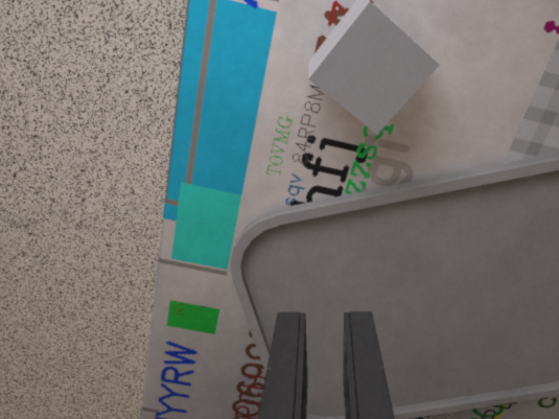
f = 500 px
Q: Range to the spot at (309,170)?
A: 34.1 cm
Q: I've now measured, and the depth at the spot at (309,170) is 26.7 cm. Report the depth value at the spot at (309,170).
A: 26.7 cm
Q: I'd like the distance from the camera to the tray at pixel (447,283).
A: 29.1 cm
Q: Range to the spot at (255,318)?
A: 30.3 cm
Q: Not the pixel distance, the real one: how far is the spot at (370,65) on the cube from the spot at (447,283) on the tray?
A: 14.9 cm
